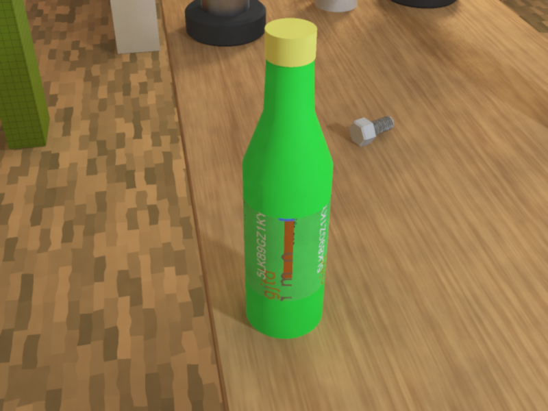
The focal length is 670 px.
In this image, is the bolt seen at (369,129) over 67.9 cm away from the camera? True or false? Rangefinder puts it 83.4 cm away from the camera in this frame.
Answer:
True.
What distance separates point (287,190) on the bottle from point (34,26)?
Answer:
Straight line: 281.8 cm.
